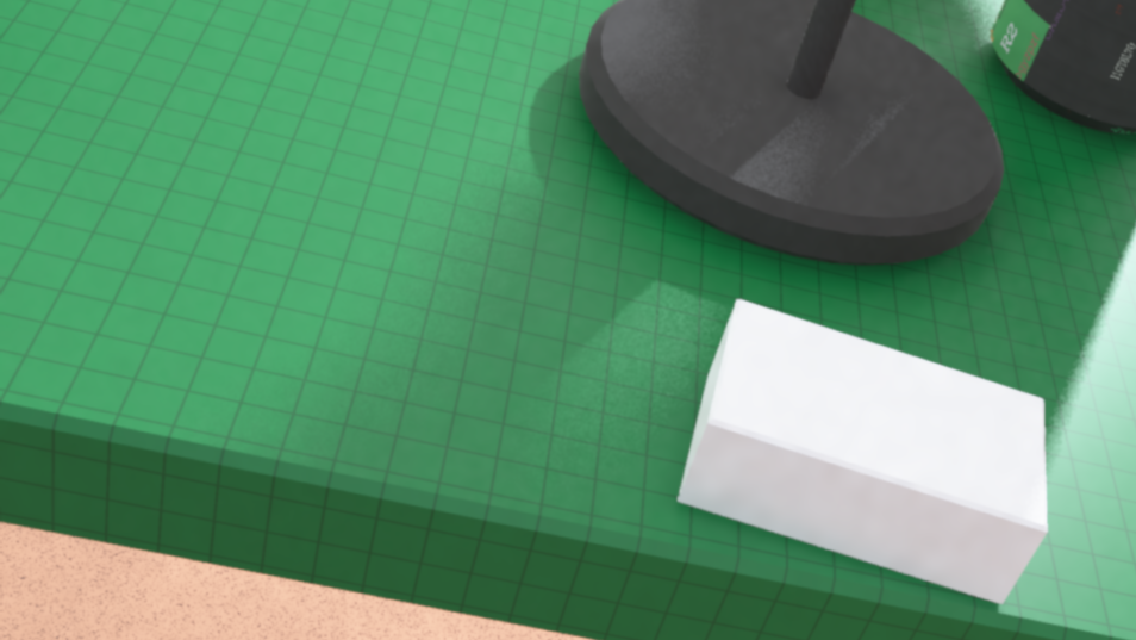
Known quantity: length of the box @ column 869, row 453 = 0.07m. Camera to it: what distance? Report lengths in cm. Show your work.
Actual size ≈ 7.0 cm (your figure)
Edges: (703, 398), (1046, 508)
Size in the image = √((1046 − 703)² + (508 − 398)²) = 360 px
Focal length ≈ 1550 px
Depth = focal length × actual size / size in the image = 1550 × 7.0 / 360 = 30.1 cm
